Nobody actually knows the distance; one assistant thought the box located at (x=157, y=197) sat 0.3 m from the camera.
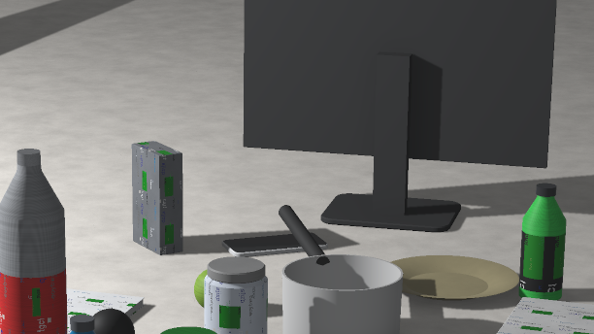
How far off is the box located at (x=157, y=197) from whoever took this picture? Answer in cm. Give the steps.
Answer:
Actual span ≈ 17.6 cm
Edge pixels: (156, 142), (158, 253)
Apparent span = √((158 − 156)² + (253 − 142)²) = 111 px
Focal length ≈ 2100 px
Distance = focal length × actual span ÷ apparent span = 2100 × 17.6 ÷ 111 = 333.0 cm
